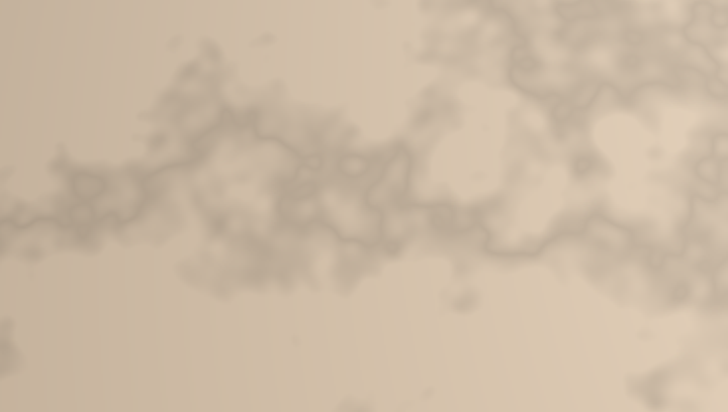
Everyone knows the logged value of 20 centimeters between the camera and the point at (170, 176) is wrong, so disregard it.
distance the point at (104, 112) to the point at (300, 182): 5.8 centimeters
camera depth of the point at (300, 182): 29.7 centimeters
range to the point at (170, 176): 30.2 centimeters
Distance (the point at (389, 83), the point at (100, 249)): 8.7 centimeters
